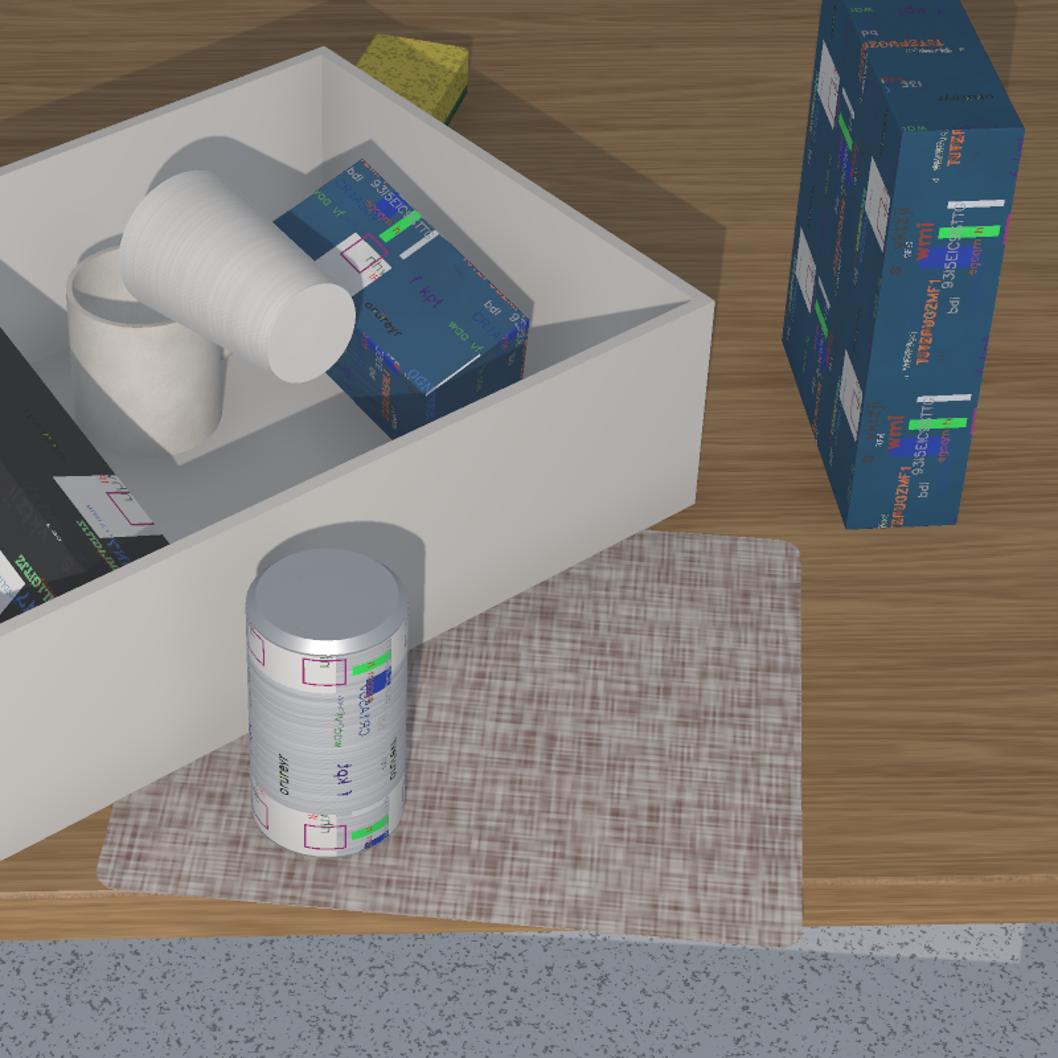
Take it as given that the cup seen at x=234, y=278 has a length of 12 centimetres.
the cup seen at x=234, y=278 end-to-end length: 12 centimetres
